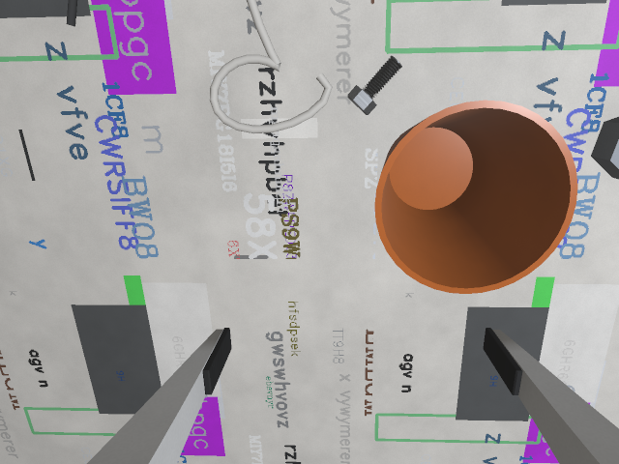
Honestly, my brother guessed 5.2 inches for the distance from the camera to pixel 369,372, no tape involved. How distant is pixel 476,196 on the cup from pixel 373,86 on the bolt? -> 3.7 inches
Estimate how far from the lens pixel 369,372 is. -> 12.4 inches
